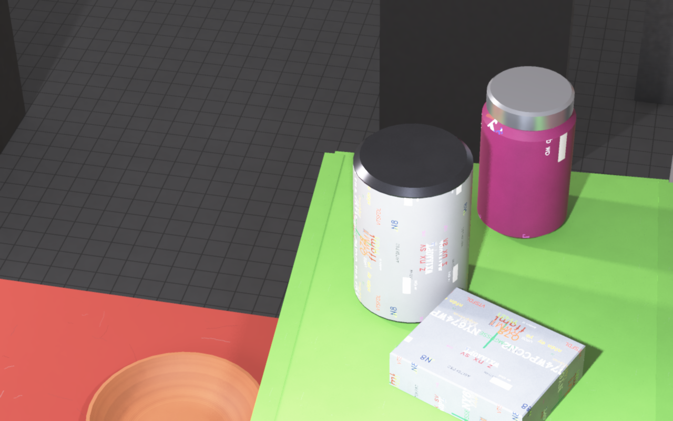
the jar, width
That'd be about 2.4 inches.
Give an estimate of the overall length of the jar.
Roughly 4.5 inches.
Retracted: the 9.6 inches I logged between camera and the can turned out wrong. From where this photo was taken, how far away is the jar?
The depth is 41.9 inches.
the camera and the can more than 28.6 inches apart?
yes
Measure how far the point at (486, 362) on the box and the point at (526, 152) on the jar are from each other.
My estimate is 6.1 inches.
